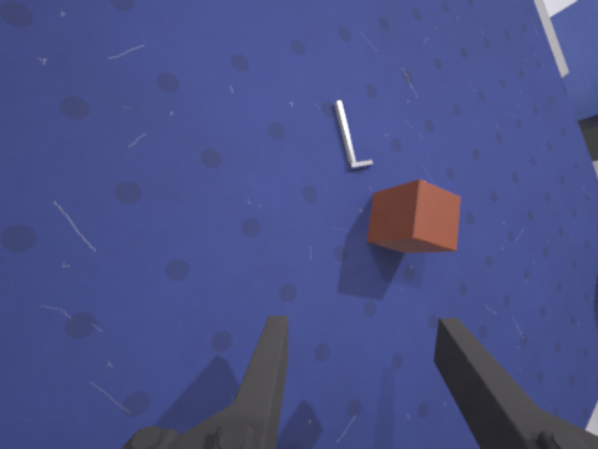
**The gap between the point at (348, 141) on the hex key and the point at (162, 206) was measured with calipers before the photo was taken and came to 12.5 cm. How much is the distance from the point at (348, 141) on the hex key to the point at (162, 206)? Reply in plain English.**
Based on your figure, 12.5 cm.

